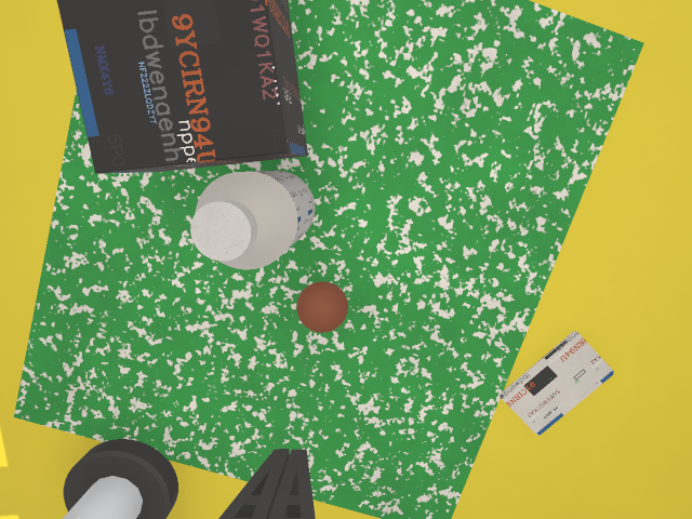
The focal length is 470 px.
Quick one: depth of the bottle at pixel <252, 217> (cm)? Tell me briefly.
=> About 24.4 centimetres from the camera.
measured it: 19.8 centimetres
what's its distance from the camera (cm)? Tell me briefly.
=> From what you told me, 19.8 centimetres.
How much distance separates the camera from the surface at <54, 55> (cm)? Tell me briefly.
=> 29.5 centimetres from the camera.
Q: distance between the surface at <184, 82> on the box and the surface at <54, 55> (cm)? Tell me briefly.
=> Straight line: 12.7 centimetres.
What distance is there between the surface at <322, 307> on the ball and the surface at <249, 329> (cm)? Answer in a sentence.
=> I get 6.7 centimetres.
